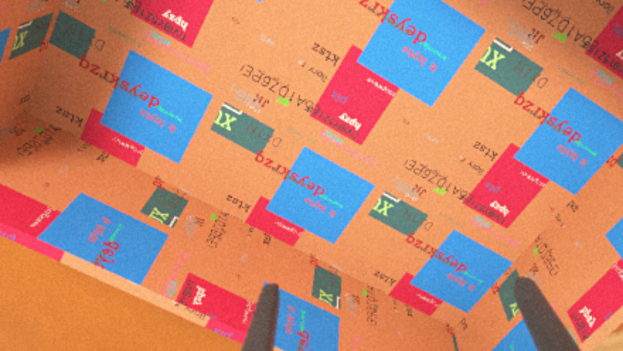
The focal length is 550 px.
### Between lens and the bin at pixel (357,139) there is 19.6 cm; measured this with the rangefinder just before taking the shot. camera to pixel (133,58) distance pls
Approx. 19 cm

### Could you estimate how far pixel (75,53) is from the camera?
Approx. 19.1 cm

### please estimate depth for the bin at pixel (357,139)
19.6 cm

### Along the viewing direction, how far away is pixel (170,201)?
Approx. 20.1 cm

